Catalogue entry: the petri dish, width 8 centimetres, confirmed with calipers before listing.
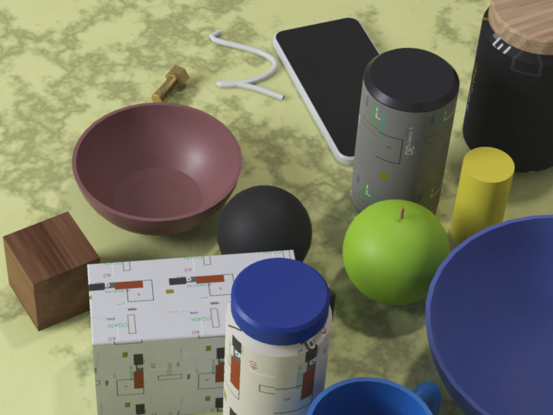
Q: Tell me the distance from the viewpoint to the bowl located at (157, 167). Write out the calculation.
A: Actual size ≈ 12.1 cm
Edges: (72, 169), (241, 169)
Apparent size = 241 - 72 = 169 px
Focal length ≈ 1470 px
Depth = focal length · actual size / apparent size = 1470 · 12.1 / 169 = 105.2 cm
